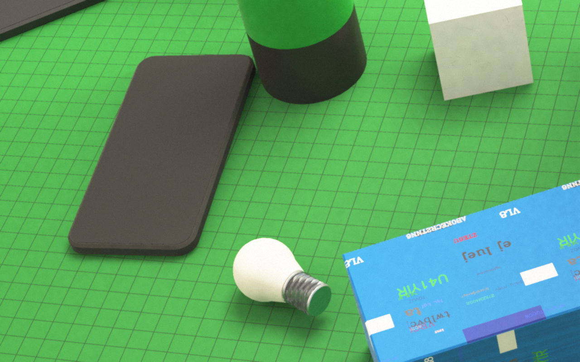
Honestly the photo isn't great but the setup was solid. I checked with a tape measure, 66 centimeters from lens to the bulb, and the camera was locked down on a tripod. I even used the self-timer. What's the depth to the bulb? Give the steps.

Distance from the camera ≈ 66.0 cm (as stated)
Answer: 66.0 cm
